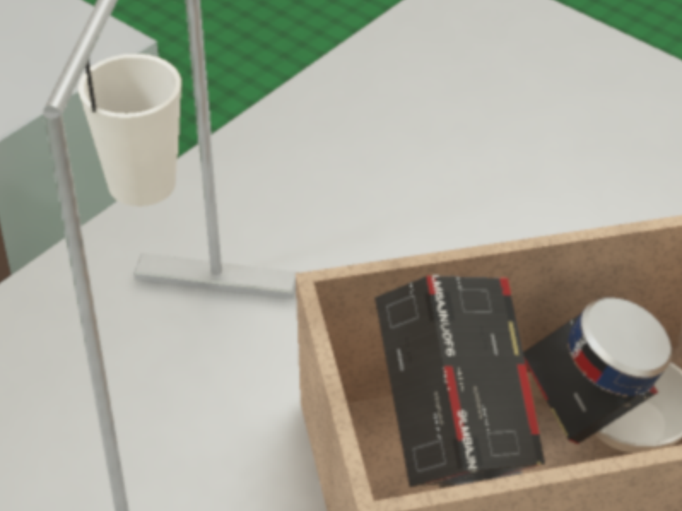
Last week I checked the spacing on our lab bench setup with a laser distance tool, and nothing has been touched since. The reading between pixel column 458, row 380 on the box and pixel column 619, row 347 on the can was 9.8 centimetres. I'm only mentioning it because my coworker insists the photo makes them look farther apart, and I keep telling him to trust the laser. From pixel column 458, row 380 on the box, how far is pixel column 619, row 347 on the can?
9.8 centimetres.
